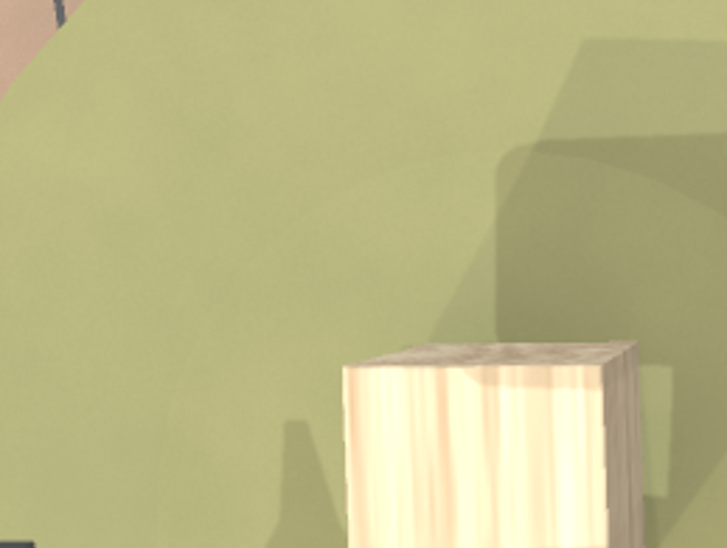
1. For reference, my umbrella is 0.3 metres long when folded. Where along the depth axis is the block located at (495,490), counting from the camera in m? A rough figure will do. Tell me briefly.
Maybe 0.15 metres.
